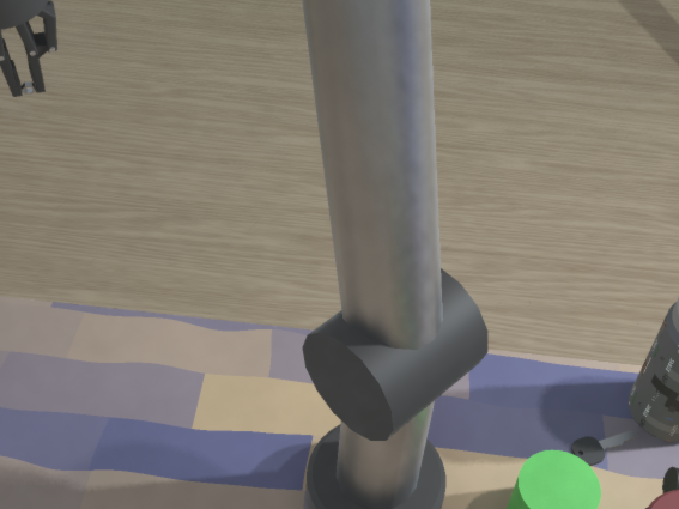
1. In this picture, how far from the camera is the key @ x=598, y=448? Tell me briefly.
Close to 30.5 inches.
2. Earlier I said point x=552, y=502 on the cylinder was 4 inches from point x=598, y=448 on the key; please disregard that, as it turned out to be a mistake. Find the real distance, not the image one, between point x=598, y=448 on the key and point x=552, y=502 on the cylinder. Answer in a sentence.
It comes to 3.9 inches.
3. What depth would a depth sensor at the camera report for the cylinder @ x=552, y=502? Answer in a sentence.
It's 27.2 inches away.
